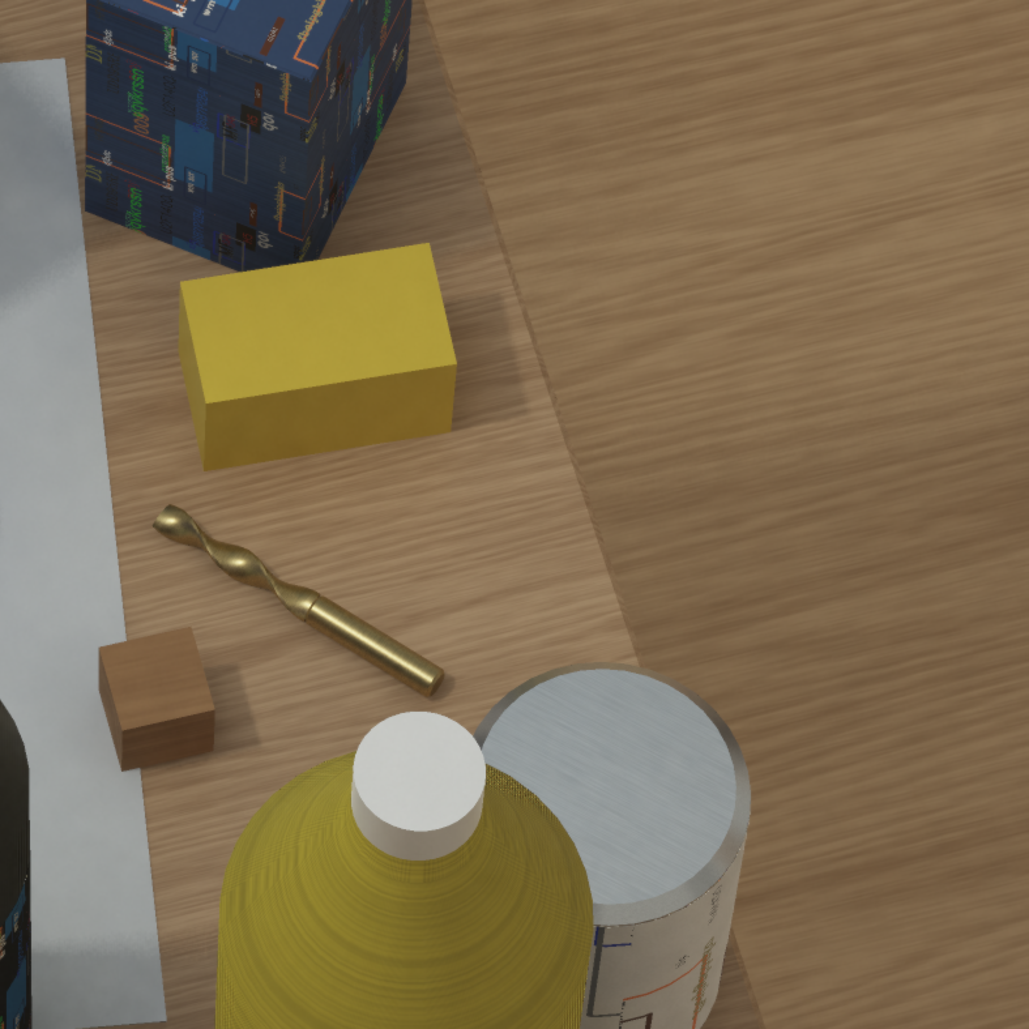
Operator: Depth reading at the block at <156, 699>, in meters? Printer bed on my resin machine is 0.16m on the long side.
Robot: Its depth is about 2.16m.
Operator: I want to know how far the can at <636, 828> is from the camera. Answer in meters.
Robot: The camera is 2.05m from the can at <636, 828>.
